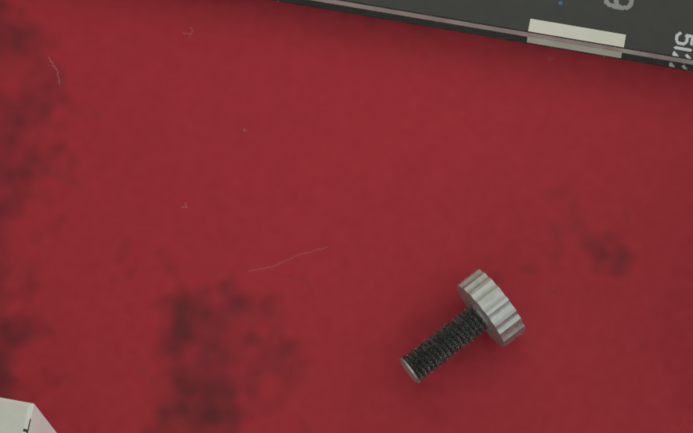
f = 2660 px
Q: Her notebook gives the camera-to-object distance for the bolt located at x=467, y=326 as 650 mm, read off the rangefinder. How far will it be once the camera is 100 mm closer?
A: That comes to 550 mm.
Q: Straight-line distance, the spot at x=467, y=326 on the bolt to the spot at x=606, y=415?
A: It comes to 42 mm.
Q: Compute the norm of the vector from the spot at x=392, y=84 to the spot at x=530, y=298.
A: It comes to 66 mm.
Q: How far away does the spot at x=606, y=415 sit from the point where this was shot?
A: The camera is 657 mm from the spot at x=606, y=415.
